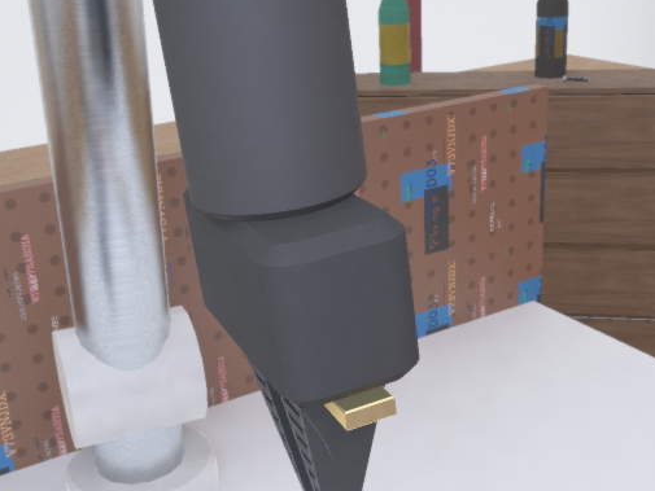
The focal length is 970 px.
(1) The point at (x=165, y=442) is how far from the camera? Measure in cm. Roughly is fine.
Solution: 77 centimetres
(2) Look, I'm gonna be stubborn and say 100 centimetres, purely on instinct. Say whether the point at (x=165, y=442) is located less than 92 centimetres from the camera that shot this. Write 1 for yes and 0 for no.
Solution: 1
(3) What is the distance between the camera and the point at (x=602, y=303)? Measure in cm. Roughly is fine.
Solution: 189 centimetres
